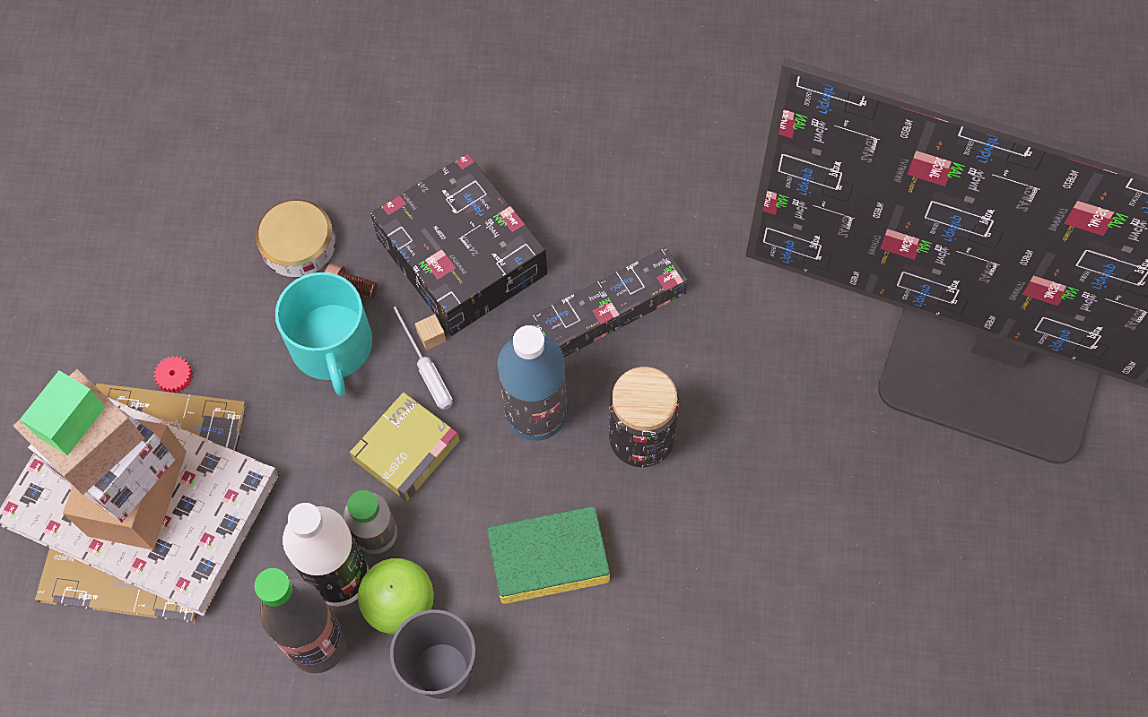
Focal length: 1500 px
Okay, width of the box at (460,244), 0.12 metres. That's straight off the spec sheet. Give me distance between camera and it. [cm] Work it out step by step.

Actual size ~ 12.0 cm (given)
Edge pixels: (410, 280), (509, 205)
Apparent size = sqrt((509 - 410)**2 + (280 - 205)**2) = 124 px
Distance from the camera = focal length * actual size / apparent size = 1500 * 12.0 / 124 = 145.2 cm
